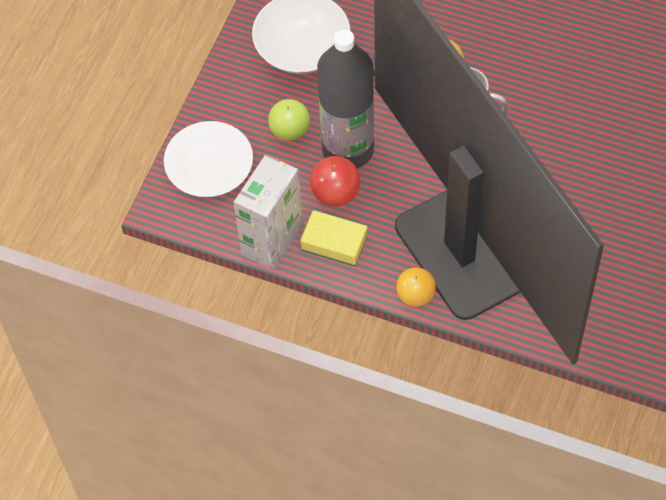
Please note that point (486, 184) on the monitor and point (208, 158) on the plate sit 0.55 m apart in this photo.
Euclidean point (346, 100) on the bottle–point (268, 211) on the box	0.22 m
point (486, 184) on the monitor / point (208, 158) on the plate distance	0.55 m
